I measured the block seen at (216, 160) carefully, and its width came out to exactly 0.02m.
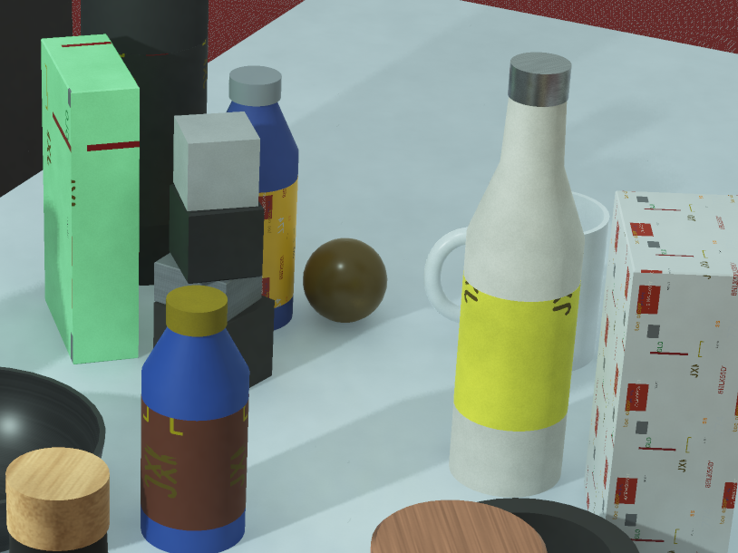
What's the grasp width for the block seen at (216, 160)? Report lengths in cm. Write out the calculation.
True span ≈ 2.0 cm, as given
Answer: 2.0 cm
